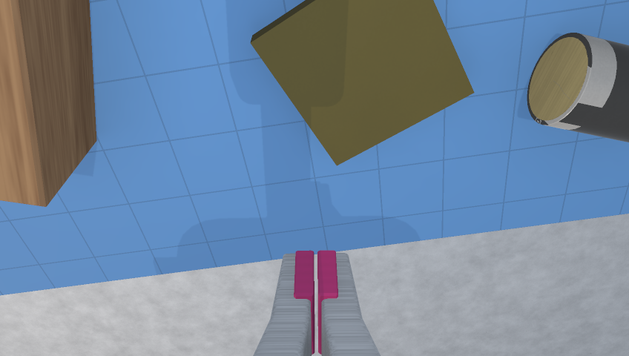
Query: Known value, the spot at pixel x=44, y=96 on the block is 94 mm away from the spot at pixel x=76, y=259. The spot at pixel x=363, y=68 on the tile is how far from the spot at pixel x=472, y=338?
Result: It comes to 1326 mm.
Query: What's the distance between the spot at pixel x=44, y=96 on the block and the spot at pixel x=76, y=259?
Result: 94 mm
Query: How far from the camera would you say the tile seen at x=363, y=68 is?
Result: It's 131 mm away.
